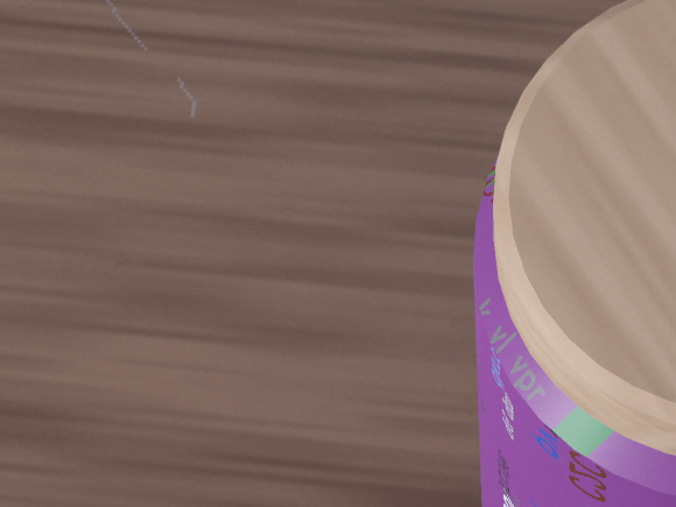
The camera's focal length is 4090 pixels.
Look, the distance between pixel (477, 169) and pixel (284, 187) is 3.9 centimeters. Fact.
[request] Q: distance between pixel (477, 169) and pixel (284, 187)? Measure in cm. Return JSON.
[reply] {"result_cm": 3.9}
